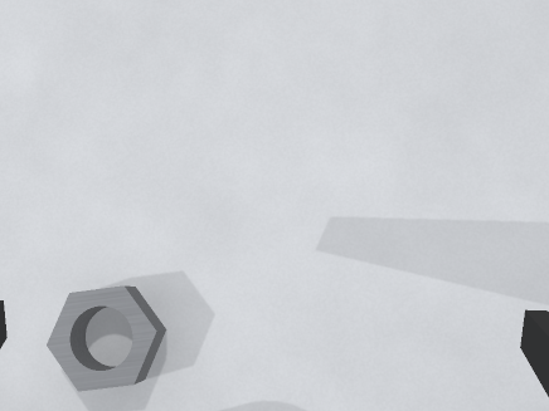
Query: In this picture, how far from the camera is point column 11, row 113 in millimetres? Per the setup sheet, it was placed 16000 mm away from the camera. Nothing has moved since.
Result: That 16000 mm doesn't fit this picture. I'd estimate 217 mm.
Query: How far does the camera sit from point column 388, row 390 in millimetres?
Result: 201 mm.
